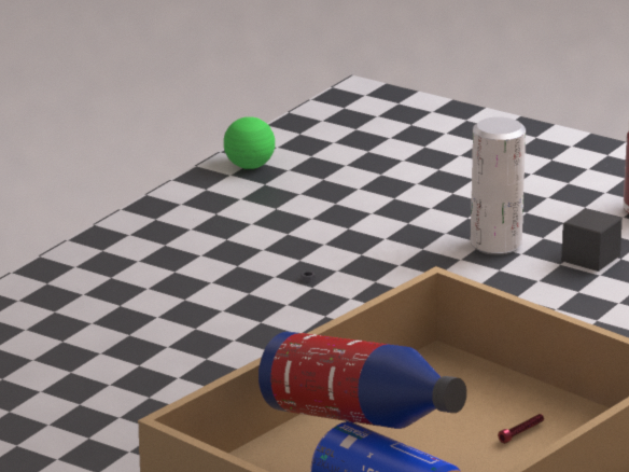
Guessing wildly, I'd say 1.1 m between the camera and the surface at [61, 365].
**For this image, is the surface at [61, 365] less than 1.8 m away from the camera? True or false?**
False.

